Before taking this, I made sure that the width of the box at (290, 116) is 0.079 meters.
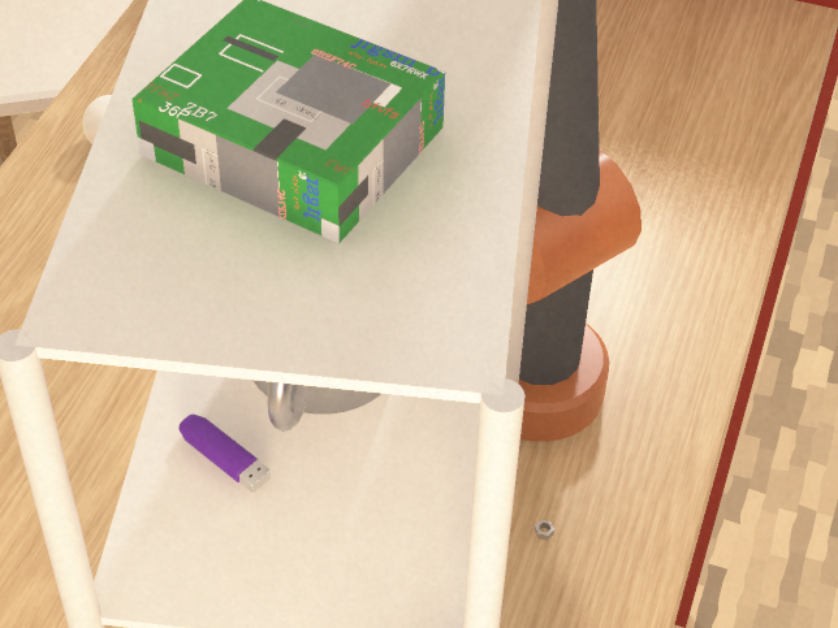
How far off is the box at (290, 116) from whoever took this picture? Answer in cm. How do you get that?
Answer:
Actual size = 7.9 cm (as stated)
Opposite edges: (176, 61), (407, 164)
Apparent size = √((407 - 176)² + (164 - 61)²) = 253 px
Focal length ≈ 1560 px
Distance = focal length × actual size / apparent size = 1560 × 7.9 / 253 = 48.7 cm
